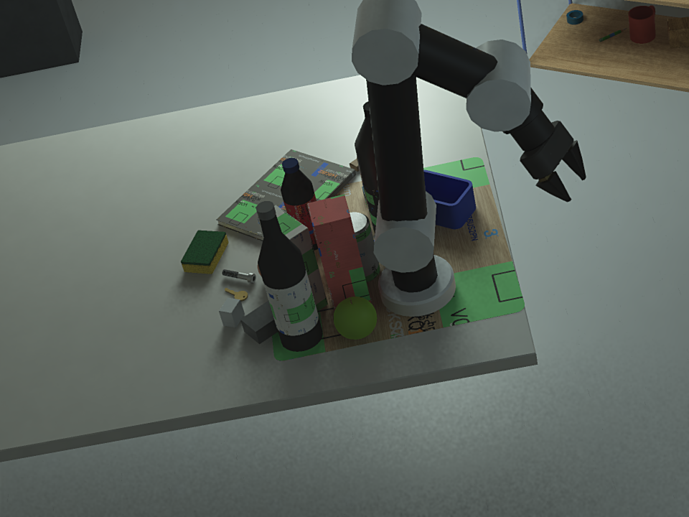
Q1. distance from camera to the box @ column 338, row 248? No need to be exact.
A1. 254 cm

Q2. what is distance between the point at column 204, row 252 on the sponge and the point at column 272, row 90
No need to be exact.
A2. 164 cm

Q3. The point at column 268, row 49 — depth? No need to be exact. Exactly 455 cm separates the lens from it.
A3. 455 cm

